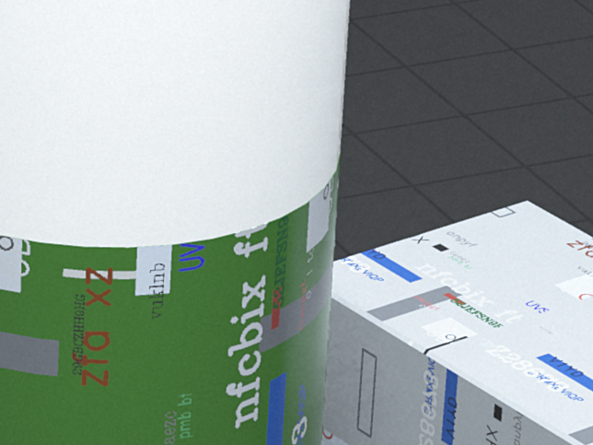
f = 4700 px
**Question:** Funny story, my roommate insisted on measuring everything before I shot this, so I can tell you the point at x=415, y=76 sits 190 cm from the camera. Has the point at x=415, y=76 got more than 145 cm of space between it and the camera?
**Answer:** yes

